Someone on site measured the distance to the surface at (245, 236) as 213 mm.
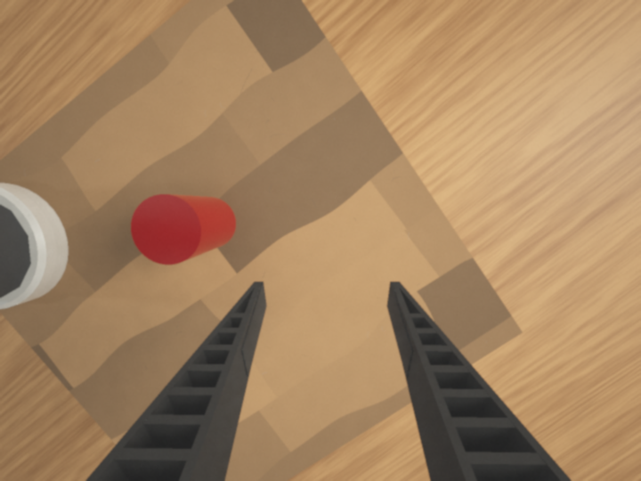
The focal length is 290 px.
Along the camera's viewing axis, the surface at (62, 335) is 225 mm out.
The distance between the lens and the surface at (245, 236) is 213 mm.
